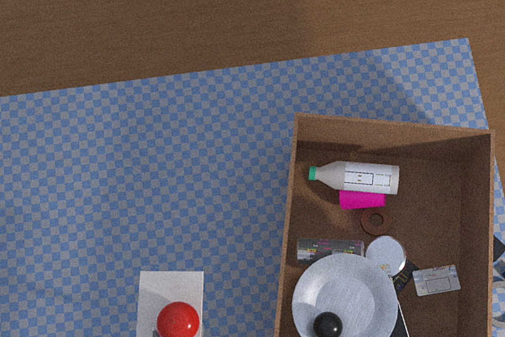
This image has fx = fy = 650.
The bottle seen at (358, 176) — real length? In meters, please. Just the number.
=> 0.19
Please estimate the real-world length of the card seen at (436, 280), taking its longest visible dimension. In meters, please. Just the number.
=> 0.08
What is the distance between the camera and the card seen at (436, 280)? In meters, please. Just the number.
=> 1.31
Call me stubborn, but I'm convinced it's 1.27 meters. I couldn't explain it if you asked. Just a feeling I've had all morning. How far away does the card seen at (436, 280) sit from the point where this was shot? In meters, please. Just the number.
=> 1.31
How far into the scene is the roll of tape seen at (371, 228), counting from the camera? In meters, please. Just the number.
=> 1.45
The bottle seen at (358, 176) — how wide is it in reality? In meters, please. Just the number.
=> 0.06
